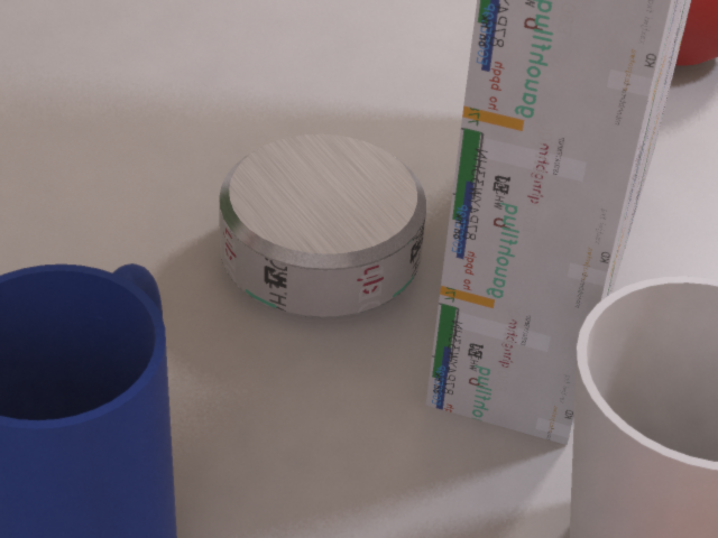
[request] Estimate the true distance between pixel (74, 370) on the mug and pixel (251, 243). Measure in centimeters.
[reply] 12.1 cm
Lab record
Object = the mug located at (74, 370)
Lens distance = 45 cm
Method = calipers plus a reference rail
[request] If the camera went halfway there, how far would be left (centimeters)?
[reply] 22.5 cm
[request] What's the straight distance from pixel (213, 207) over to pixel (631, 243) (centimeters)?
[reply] 18.2 cm
